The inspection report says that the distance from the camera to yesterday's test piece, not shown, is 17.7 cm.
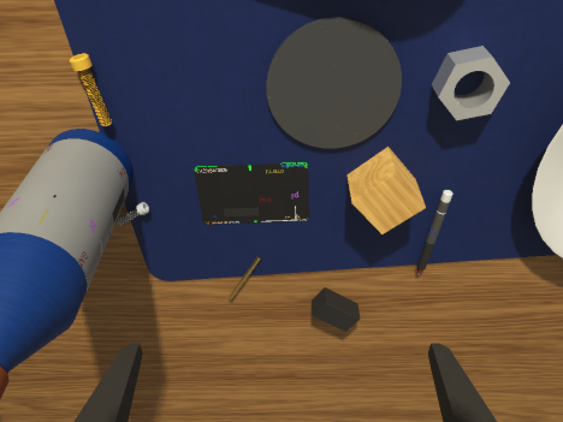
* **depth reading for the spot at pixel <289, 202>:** 40.9 cm
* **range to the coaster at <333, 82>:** 34.8 cm
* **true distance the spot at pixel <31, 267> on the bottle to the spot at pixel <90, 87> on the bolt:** 13.7 cm
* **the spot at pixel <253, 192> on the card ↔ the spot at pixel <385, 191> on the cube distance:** 10.4 cm
